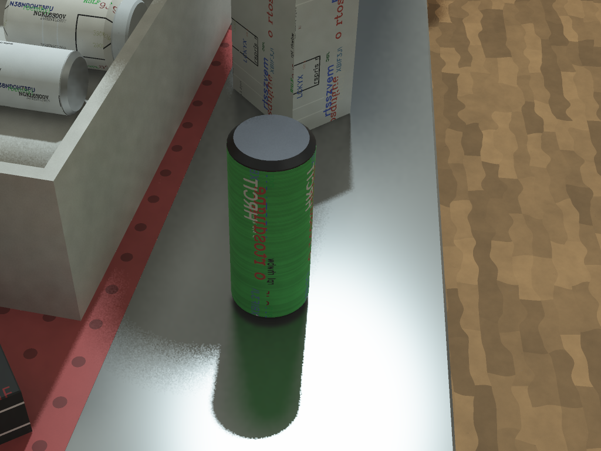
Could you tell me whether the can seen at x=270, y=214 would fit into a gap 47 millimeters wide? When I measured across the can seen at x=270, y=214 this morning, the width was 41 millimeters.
Yes.
